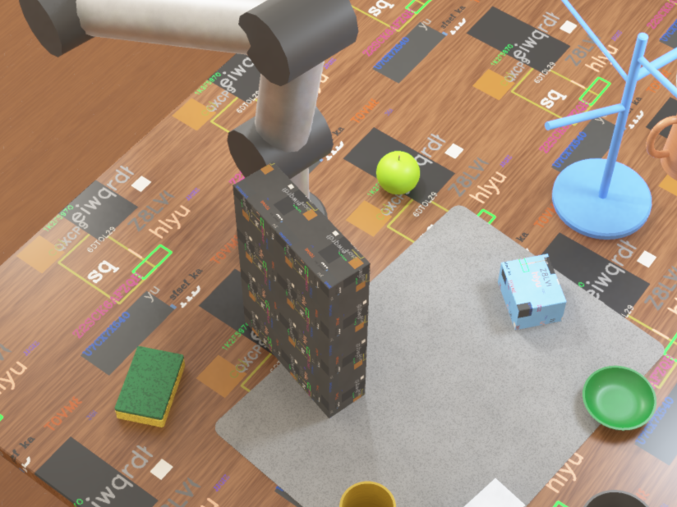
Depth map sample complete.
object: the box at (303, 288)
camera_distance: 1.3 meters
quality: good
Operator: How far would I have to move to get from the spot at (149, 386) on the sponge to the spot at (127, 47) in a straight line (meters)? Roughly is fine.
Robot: 1.2
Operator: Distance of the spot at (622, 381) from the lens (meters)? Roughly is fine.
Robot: 1.5
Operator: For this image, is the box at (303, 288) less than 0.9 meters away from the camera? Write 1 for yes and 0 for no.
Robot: 0
